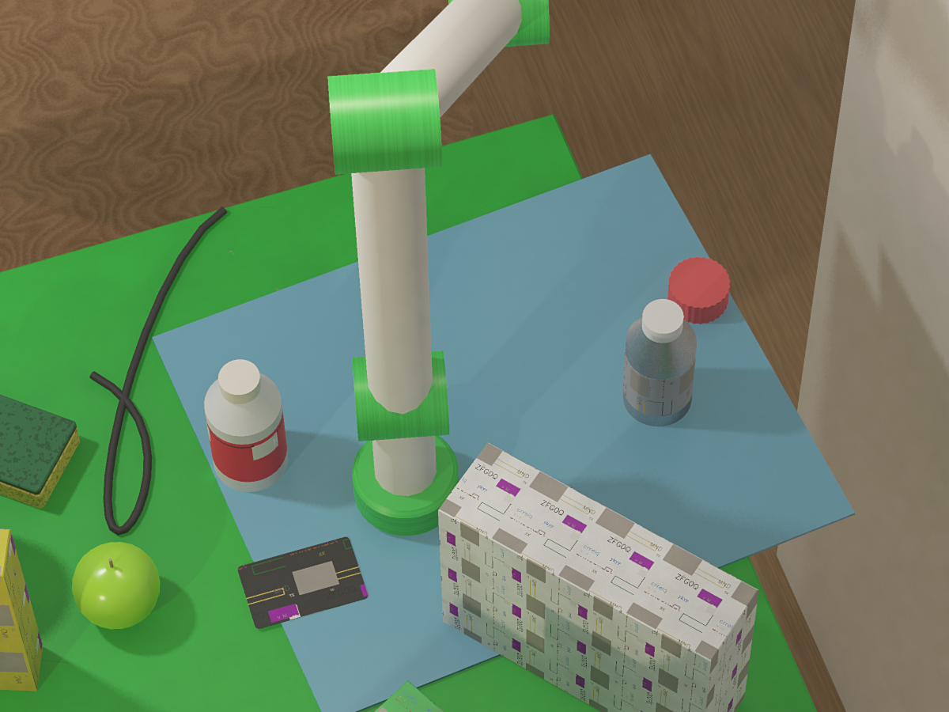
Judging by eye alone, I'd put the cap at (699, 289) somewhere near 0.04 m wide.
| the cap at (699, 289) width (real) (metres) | 0.05 |
